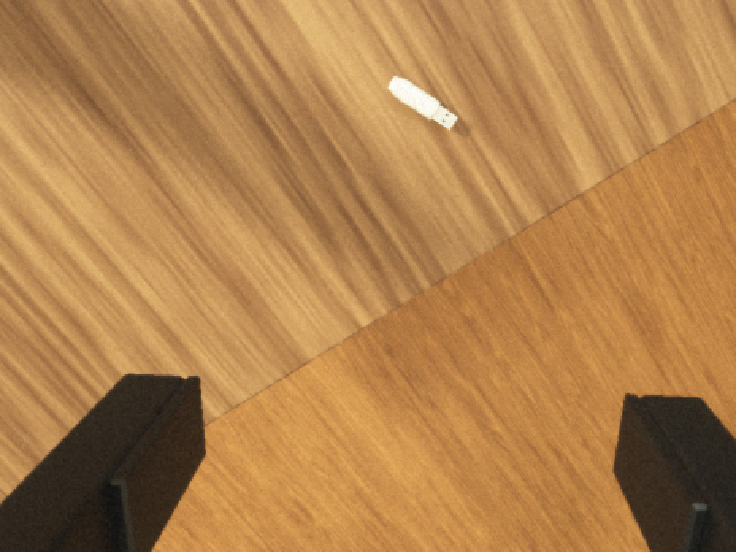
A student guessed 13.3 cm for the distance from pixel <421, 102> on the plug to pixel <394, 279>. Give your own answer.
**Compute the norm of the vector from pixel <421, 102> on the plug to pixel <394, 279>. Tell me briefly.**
I'd say 10.7 cm.

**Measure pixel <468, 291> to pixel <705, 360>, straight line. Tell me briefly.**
It's about 56.1 cm.

